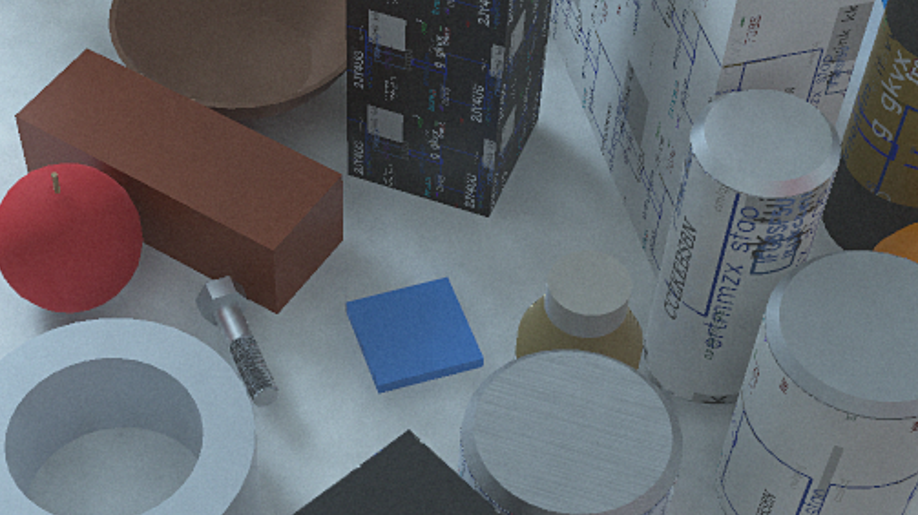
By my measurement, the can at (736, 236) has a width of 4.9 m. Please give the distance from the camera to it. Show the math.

4.9 m can't be right, so I'll go by the picture.
Actual span ≈ 4.9 cm
Endpoints: (669, 224), (796, 266)
Apparent span = √((796 − 669)² + (266 − 224)²) = 134 px
Focal length ≈ 1740 px
Depth = focal length × actual span ÷ apparent span = 1740 × 4.9 ÷ 134 = 63.6 cm
